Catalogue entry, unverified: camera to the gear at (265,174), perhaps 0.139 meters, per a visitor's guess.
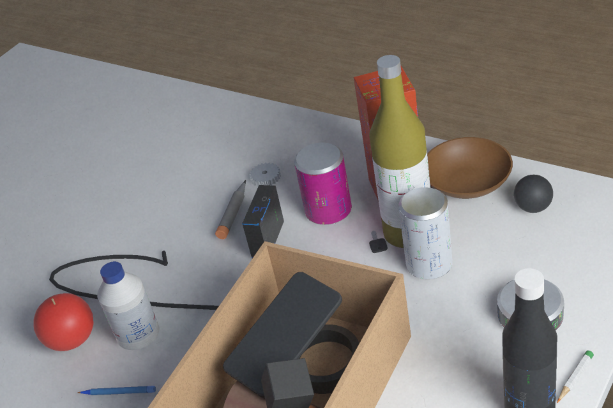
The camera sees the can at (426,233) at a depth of 1.25 meters.
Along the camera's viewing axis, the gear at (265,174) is 1.532 meters out.
